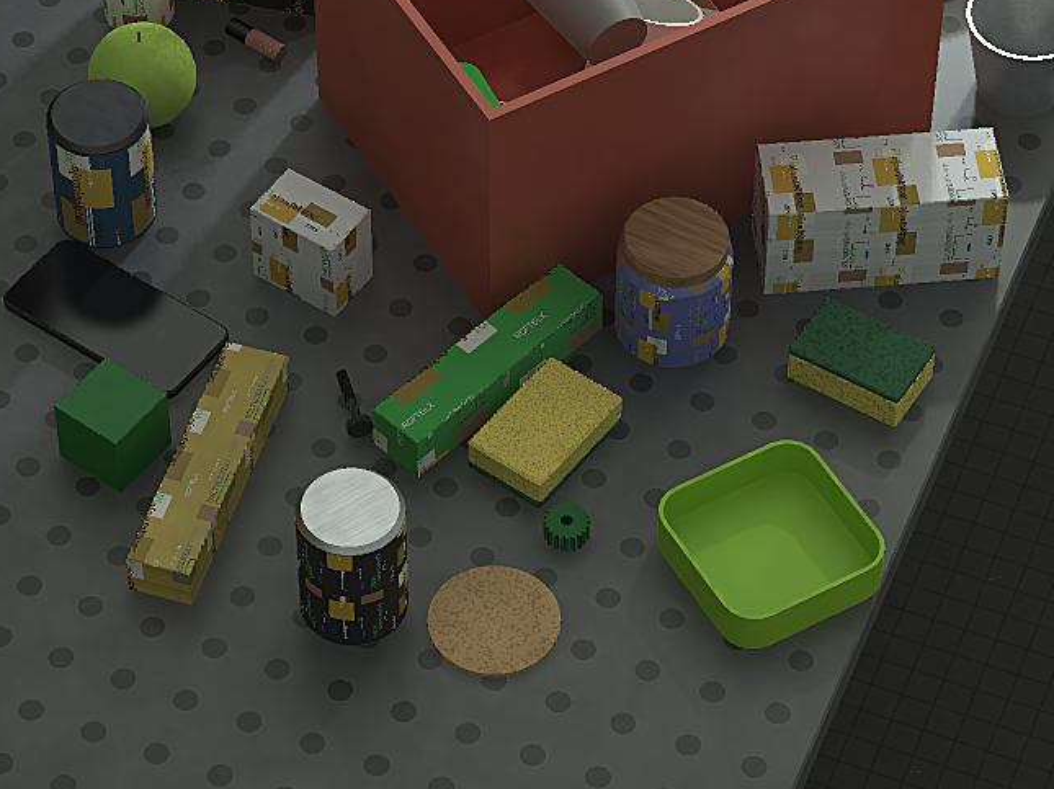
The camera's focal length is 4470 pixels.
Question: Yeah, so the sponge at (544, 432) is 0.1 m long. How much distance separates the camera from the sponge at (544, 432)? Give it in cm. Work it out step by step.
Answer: True size = 10.0 cm (from the question)
Edge pixels: (496, 483), (593, 381)
Apparent size = sqrt((593 - 496)**2 + (483 - 381)**2) = 141 px
Depth = focal length * true size / apparent size = 4470 * 10.0 / 141 = 317.0 cm
